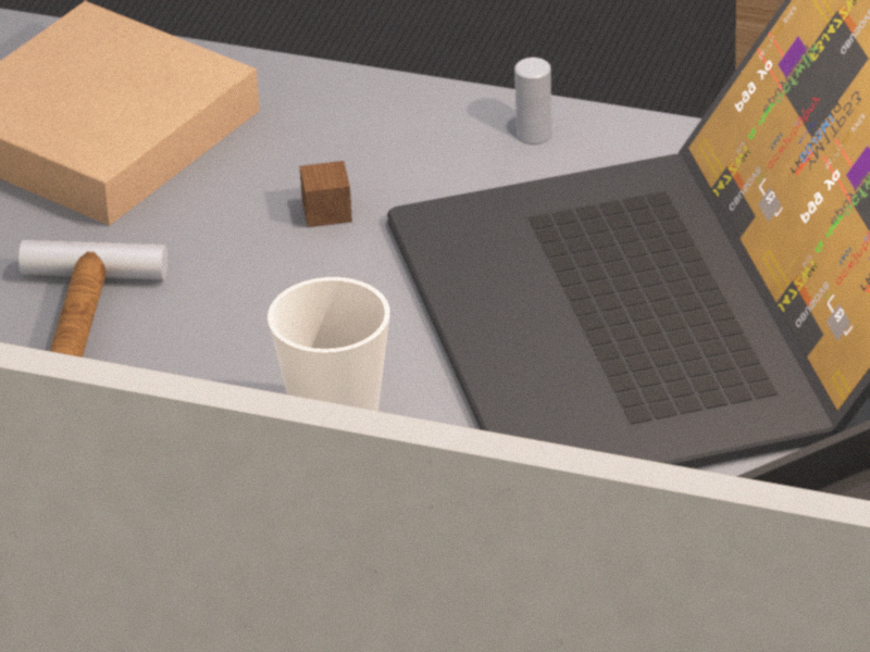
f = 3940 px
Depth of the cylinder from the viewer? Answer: Roughly 310 cm.
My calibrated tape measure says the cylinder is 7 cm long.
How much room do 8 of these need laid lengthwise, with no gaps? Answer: Going by the figure you gave, it's 56 cm.
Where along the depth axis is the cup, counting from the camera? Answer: 287 cm.
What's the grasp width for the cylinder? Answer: 3 cm wide.
